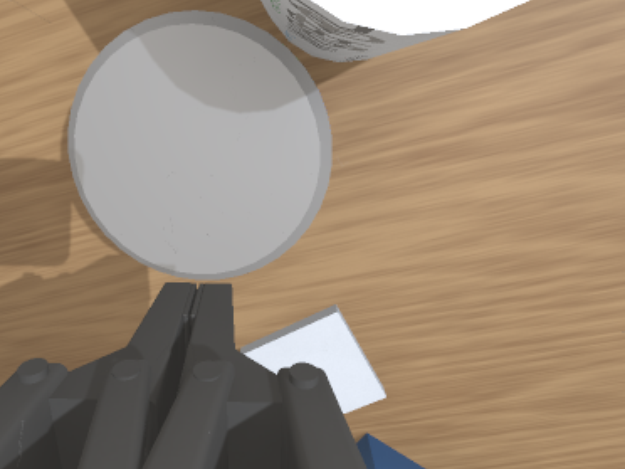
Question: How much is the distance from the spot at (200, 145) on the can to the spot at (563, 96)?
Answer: 12.7 centimetres.

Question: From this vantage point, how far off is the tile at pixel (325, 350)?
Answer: 18.8 centimetres.

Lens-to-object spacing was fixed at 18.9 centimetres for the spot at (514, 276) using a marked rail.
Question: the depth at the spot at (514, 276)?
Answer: 18.9 centimetres.

